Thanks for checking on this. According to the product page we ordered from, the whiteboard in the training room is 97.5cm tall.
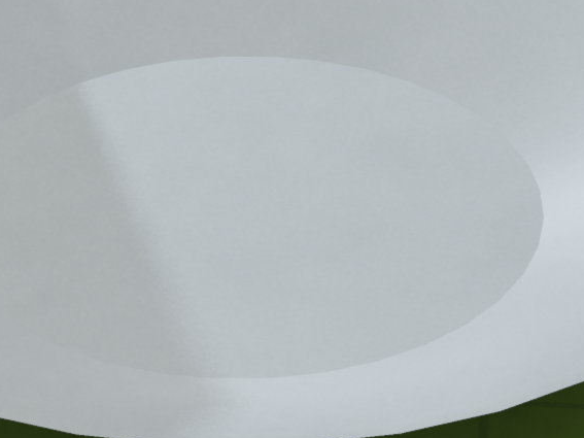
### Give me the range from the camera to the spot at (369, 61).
60.2cm.

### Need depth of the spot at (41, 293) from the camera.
53.5cm.

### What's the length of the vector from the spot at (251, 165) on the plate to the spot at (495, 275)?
5.6cm.

